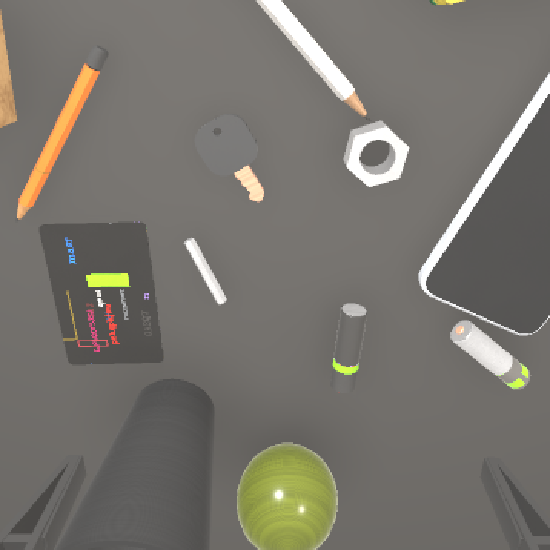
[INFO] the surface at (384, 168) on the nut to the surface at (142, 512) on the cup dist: 0.18 m
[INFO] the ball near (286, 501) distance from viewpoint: 0.277 m
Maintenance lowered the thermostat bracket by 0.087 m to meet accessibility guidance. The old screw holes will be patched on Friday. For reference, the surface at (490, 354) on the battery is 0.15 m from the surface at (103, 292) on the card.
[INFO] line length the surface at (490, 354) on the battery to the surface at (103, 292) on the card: 0.15 m
